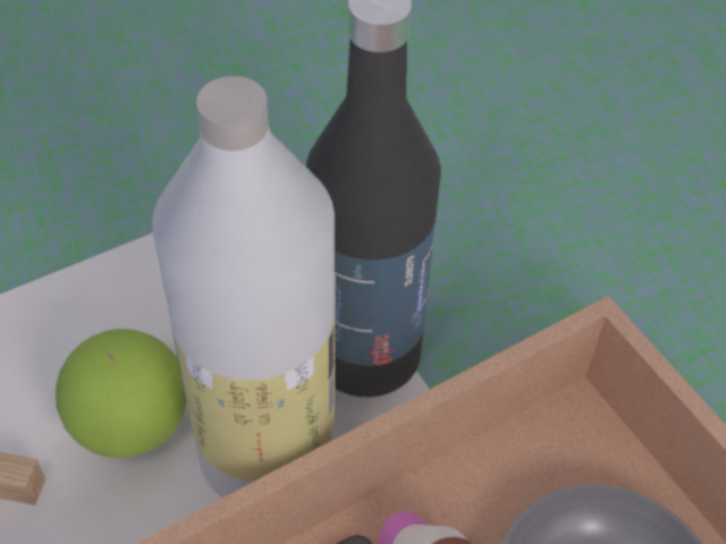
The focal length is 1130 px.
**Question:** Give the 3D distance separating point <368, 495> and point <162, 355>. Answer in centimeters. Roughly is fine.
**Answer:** 16 centimetres

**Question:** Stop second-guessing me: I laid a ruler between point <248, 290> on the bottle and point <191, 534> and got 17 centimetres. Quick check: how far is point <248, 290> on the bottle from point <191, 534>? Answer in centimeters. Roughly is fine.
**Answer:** 17 centimetres

